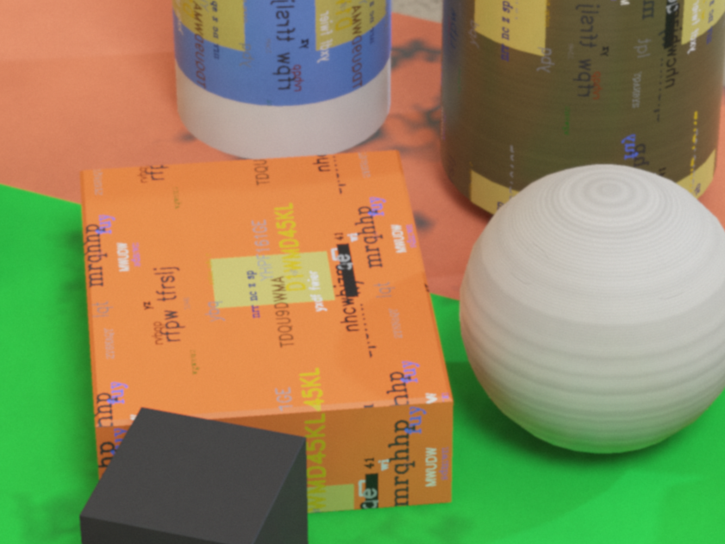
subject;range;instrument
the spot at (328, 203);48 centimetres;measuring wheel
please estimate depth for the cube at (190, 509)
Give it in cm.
41 centimetres
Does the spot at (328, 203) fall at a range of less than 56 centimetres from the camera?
Yes
